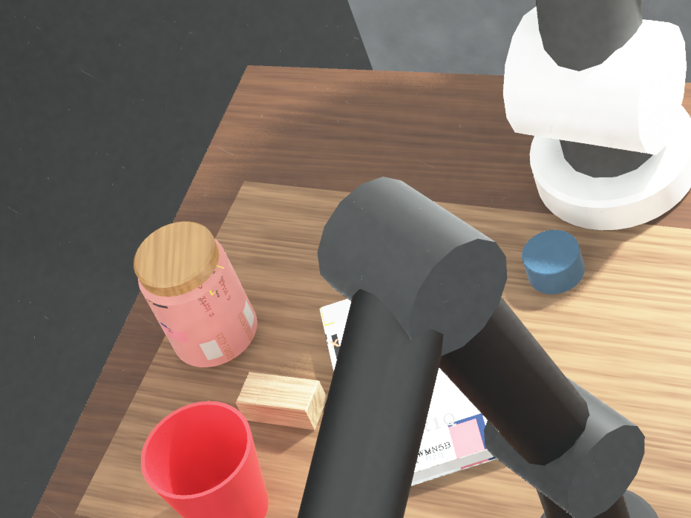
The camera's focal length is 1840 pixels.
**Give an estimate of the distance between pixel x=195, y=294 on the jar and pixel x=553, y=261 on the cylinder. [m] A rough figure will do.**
0.28 metres.

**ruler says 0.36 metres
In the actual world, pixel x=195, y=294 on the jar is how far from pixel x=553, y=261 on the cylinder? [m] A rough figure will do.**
0.36 metres.

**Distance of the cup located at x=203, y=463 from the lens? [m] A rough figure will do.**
1.8 metres.

